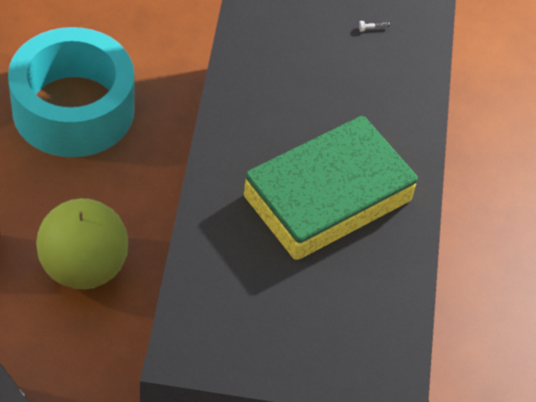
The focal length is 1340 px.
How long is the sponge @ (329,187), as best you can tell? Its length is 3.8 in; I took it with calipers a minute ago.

3.8 in

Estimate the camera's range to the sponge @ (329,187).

around 33.2 in

